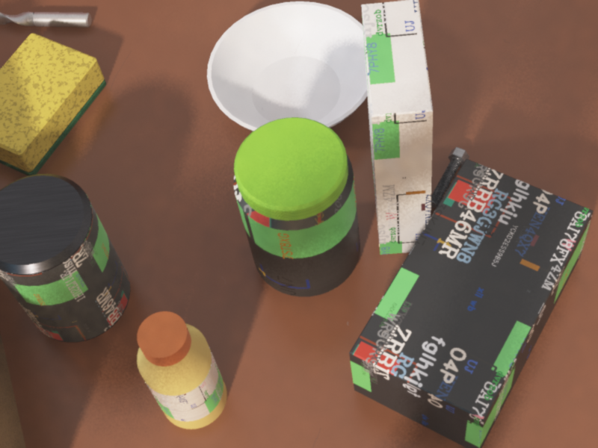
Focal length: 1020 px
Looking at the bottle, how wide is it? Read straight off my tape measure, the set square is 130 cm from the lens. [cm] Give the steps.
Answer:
Depth: about 62.1 cm
Edge pixels: (147, 385), (211, 353)
Apparent size = sqrt((211 - 147)^2 + (385 - 353)^2) = 72 px
Real size = depth * apparent size / focal length = 62.1 * 72 / 1020 = 4.4 cm
